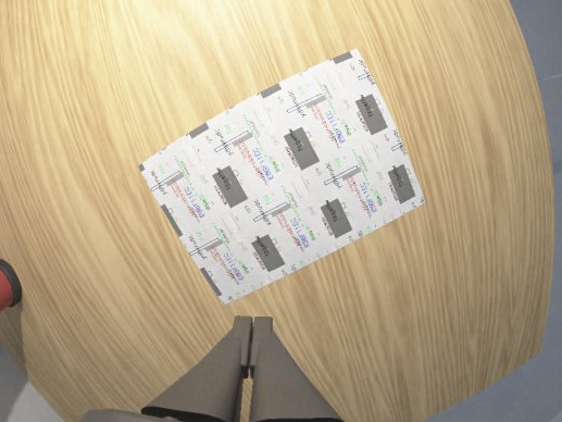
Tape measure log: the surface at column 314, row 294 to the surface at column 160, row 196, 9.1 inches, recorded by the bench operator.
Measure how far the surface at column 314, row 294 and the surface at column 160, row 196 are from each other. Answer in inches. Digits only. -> 9.1
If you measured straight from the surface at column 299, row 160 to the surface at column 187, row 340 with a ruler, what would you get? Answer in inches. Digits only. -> 11.7
